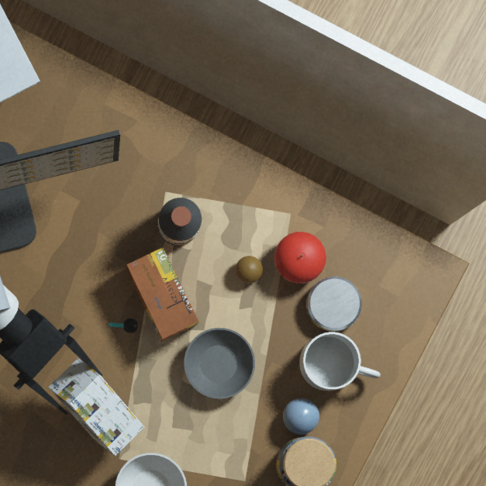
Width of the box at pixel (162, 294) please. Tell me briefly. I'd put it at 7 cm.
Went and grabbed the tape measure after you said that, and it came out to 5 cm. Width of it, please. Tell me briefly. 5 cm
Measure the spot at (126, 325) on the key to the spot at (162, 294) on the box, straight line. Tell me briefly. 8 cm
